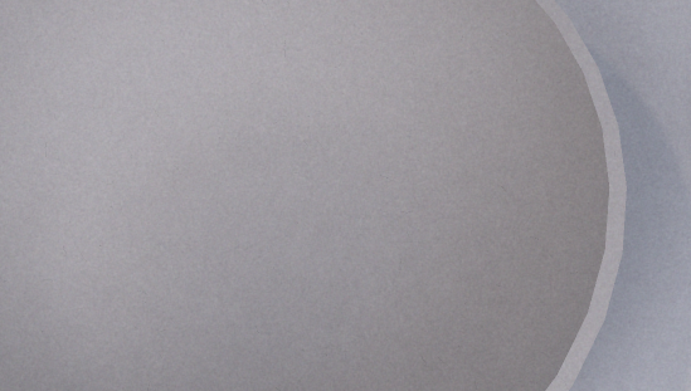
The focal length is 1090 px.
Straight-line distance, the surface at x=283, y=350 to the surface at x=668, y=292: 0.081 m.
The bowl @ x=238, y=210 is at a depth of 0.243 m.
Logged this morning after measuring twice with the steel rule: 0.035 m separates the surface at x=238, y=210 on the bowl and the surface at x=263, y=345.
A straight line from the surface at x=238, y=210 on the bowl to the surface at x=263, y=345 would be 0.035 m long.
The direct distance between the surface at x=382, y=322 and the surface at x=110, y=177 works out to 0.078 m.
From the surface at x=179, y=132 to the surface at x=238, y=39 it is 0.028 m.
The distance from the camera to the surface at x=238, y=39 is 0.276 m.
